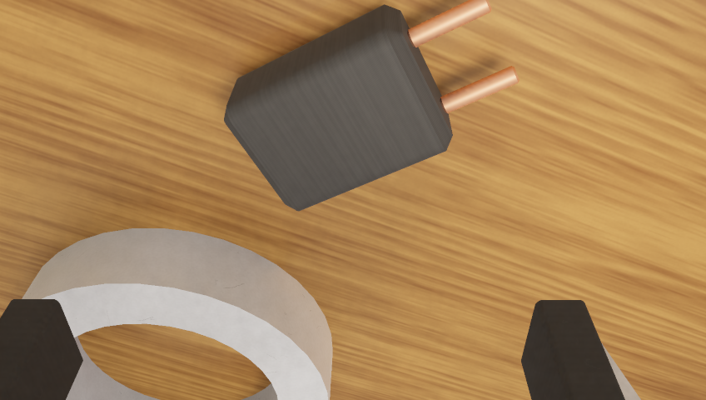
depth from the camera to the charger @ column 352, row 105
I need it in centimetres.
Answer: 13.6 centimetres
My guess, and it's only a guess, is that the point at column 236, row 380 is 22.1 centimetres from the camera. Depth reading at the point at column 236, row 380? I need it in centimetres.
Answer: 23.2 centimetres
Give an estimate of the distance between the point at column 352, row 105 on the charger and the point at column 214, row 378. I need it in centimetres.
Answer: 14.2 centimetres
